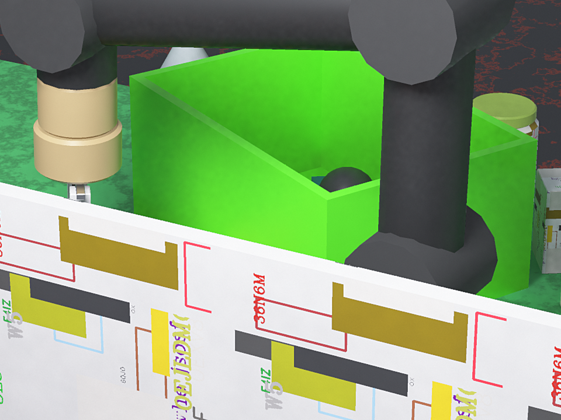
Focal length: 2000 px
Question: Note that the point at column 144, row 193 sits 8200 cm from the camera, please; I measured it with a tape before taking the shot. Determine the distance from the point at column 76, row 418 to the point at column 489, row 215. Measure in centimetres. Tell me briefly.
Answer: About 49 cm apart.

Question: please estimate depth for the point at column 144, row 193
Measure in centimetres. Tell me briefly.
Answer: It looks closer to 222 cm, so I'd double-check that 8200 cm.

